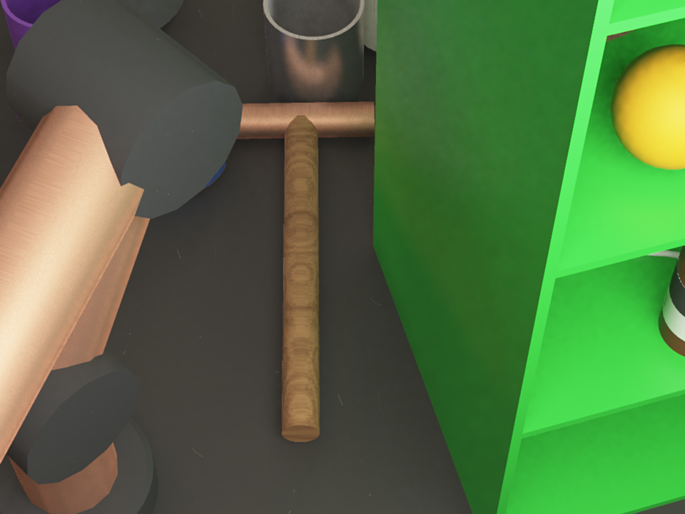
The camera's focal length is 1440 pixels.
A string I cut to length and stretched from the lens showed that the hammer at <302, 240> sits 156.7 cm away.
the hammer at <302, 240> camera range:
156.7 cm
